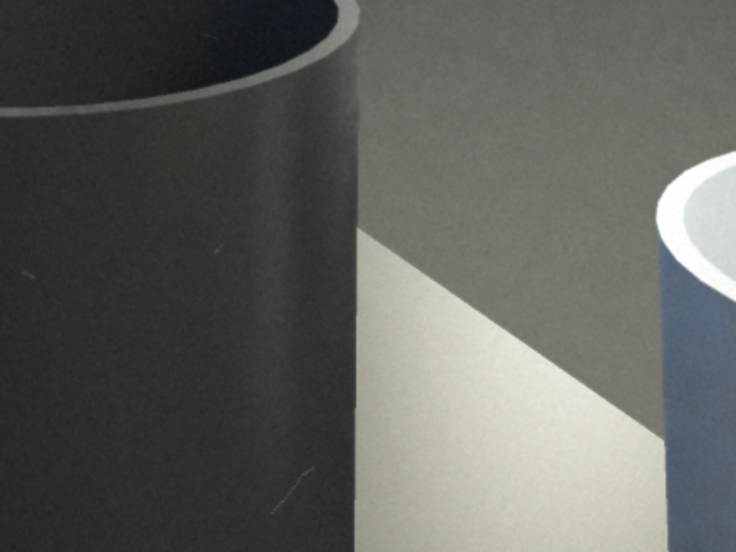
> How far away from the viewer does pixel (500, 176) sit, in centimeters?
202.8 centimetres.
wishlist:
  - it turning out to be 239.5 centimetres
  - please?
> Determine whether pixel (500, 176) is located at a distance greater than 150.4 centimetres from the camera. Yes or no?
Yes.
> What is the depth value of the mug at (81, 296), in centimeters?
19.6 centimetres.
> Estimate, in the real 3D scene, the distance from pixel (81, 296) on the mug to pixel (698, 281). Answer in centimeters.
7.7 centimetres.
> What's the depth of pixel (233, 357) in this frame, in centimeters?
21 centimetres.
